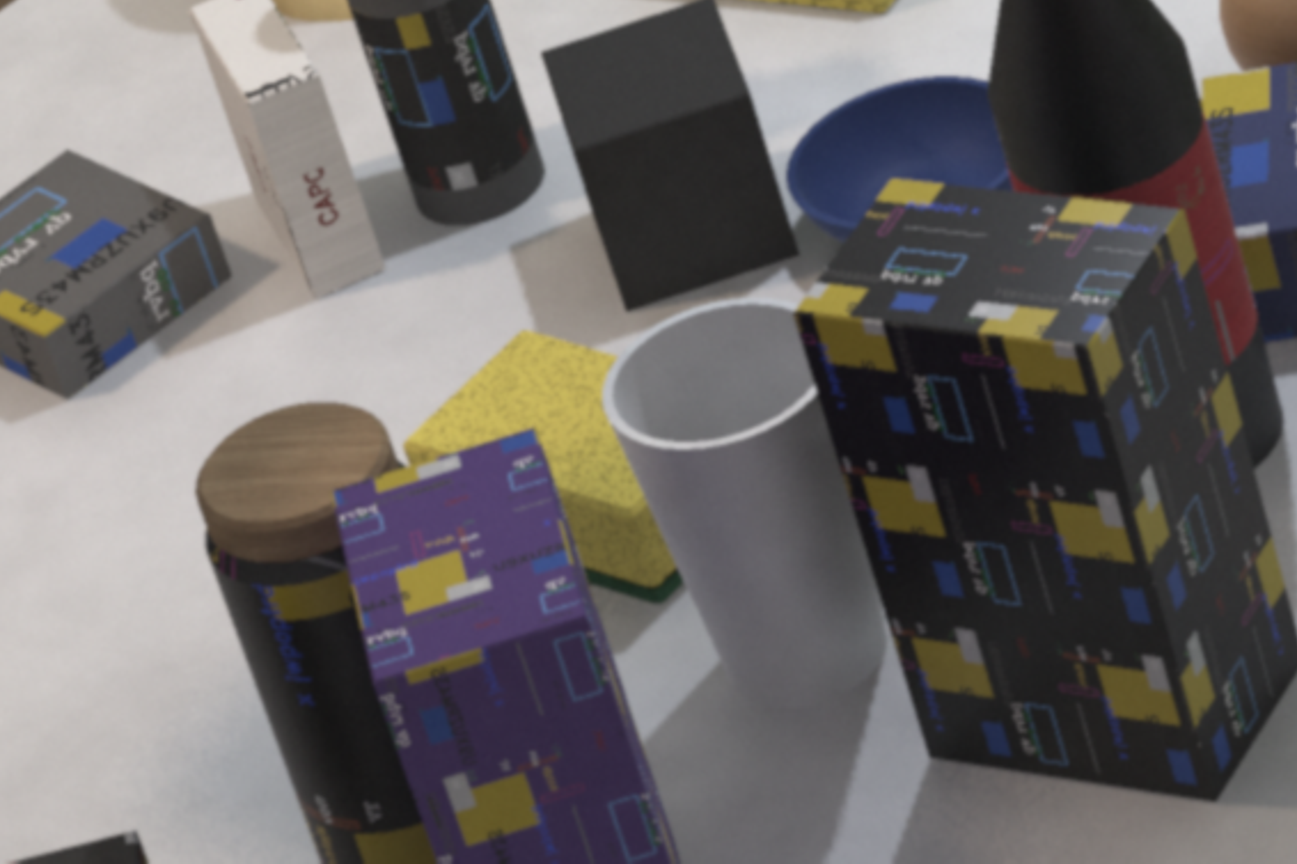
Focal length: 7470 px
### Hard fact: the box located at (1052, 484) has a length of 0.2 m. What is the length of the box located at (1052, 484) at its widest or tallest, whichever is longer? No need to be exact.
0.2 m

